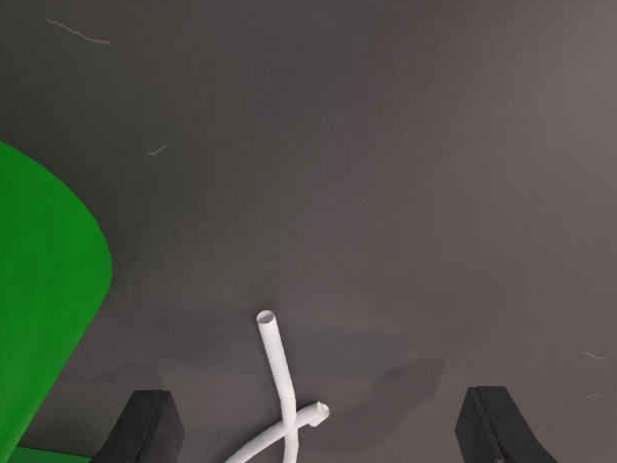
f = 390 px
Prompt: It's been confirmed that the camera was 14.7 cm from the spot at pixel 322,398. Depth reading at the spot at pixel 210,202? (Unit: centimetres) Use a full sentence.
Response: The camera is separated from the spot at pixel 210,202 by 9.6 cm.

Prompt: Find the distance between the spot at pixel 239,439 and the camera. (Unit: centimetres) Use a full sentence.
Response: The spot at pixel 239,439 has a depth from the camera of 16.5 cm.

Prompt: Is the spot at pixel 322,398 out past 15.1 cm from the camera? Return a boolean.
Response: false

